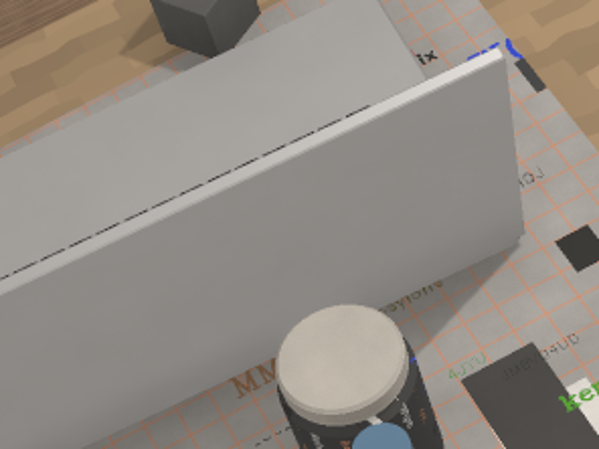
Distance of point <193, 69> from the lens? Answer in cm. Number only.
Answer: 151
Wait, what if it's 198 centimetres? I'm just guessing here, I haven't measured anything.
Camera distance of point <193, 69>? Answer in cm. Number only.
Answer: 151
